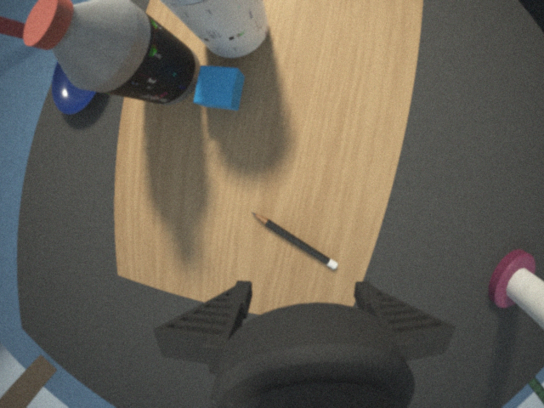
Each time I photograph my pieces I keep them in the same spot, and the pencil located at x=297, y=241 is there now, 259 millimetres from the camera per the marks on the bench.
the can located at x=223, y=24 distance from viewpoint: 149 millimetres
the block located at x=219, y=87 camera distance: 203 millimetres
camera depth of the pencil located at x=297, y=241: 259 millimetres
